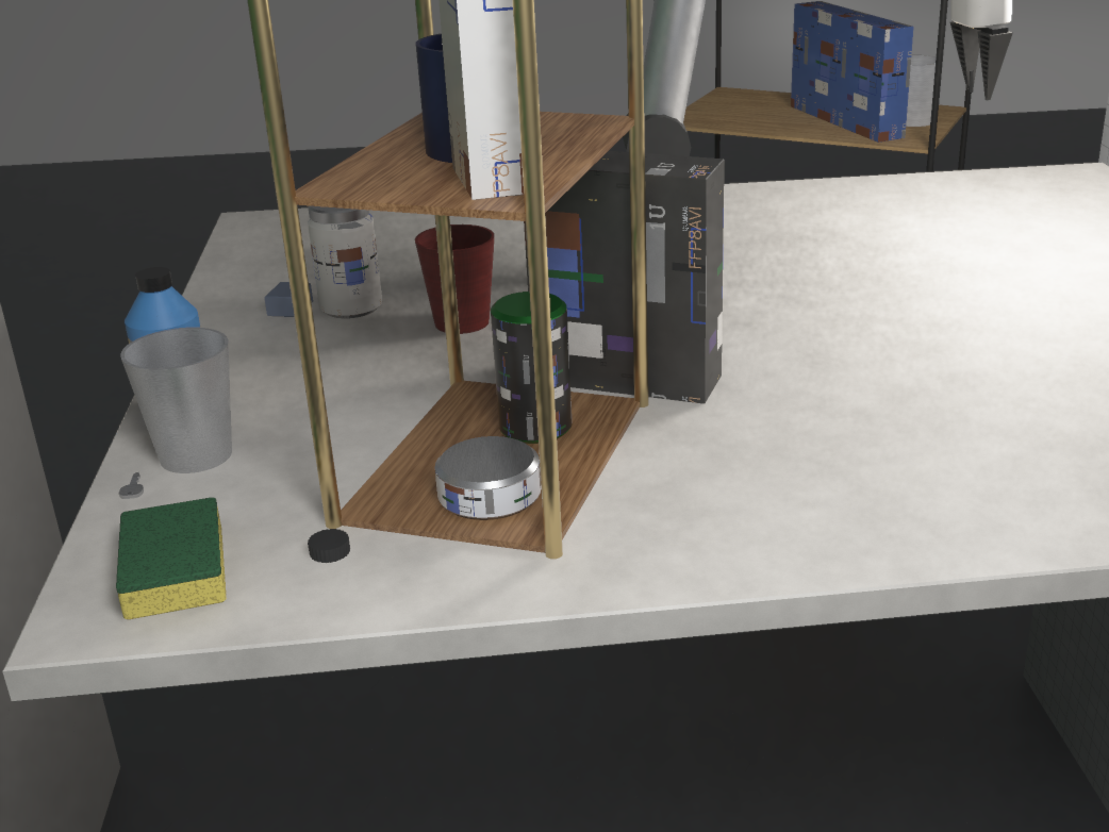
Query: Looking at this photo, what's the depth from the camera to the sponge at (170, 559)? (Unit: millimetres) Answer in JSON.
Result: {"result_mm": 963}
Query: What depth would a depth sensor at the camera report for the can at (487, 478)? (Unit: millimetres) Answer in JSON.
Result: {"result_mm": 1038}
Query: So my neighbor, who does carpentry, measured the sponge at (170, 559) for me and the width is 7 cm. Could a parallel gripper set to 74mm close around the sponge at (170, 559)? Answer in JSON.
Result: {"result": true}
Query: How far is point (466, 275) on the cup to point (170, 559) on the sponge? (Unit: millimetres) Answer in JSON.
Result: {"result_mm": 463}
